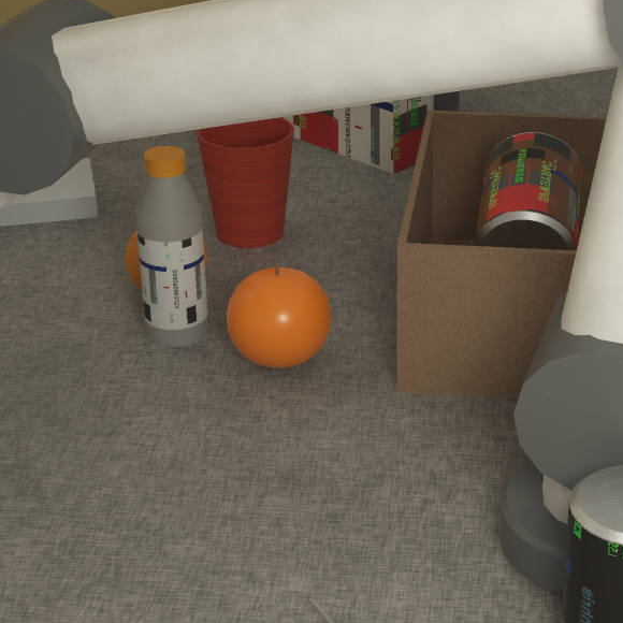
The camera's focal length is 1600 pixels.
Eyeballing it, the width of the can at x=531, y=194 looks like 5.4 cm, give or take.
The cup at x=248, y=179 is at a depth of 134.2 cm.
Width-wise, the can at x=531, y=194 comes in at 7.1 cm.
